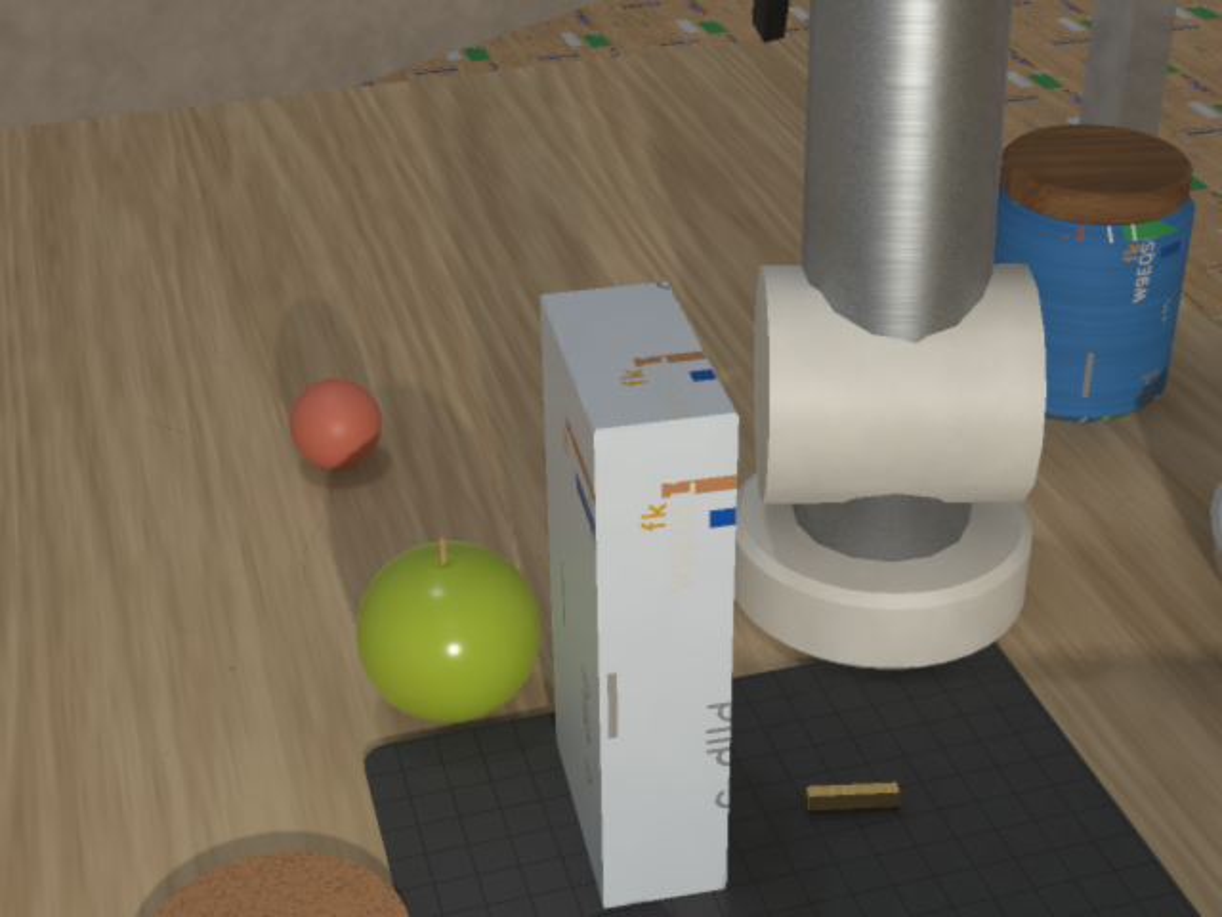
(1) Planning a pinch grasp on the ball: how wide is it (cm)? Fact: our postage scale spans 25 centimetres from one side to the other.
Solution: Width-wise, the ball comes in at 3.9 centimetres.
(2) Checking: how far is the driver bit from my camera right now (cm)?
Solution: The driver bit sits 62.6 centimetres from the camera.
